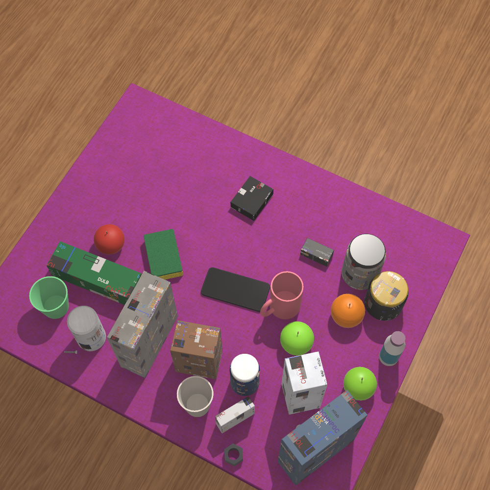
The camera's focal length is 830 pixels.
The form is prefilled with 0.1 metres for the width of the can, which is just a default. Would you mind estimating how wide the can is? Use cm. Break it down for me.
Distance from the camera ≈ 177.9 cm
Opposite edges: (73, 335), (100, 321)
Size in pixels = √((100 − 73)² + (335 − 321)²) = 30 px
Physical size = distance from the camera × size in pixels ÷ focal length = 177.9 × 30 ÷ 830 = 6.4 cm
